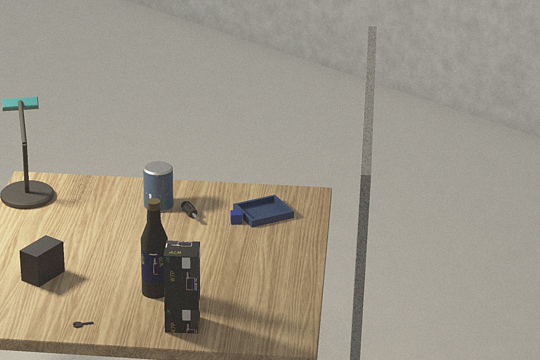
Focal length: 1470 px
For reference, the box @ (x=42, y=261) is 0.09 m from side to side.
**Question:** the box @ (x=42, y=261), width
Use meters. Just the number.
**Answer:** 0.09

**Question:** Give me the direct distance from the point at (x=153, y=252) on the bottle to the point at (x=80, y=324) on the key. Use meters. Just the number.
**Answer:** 0.19

